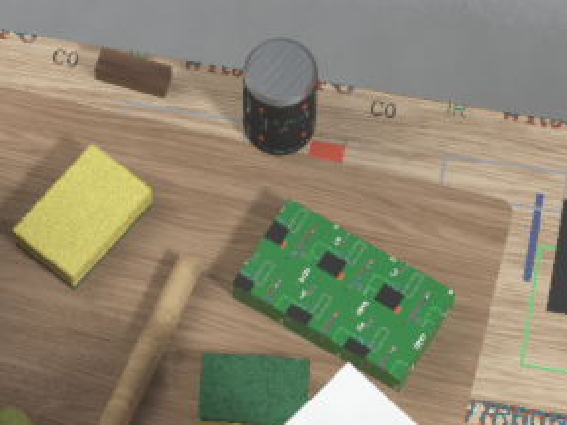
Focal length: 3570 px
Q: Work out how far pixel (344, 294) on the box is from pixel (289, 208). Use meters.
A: 0.1 m
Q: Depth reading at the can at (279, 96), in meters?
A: 3.16 m
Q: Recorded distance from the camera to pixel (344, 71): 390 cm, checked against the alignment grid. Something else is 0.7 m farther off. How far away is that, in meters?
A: 4.6 m
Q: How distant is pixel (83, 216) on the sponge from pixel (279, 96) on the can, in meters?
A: 0.2 m
